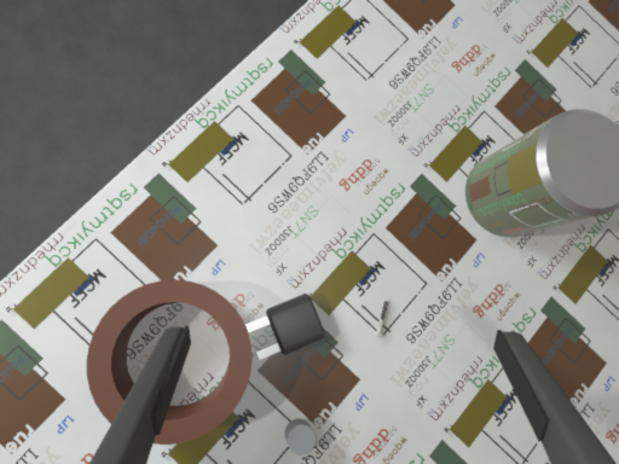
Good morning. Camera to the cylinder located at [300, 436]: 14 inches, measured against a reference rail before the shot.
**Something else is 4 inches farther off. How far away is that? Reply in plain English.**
Going by the figure you gave, it's 18 inches.

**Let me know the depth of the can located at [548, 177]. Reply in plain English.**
The depth is 12.6 inches.

